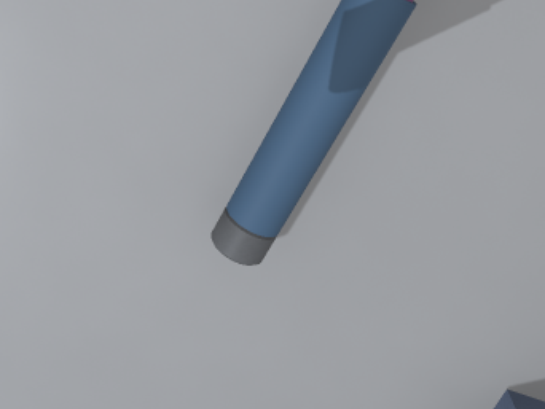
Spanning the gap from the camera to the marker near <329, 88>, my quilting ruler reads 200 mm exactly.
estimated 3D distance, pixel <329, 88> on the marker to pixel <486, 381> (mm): 127
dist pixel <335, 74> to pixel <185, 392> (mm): 129
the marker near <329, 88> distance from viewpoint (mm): 200
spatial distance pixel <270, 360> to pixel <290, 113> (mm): 95
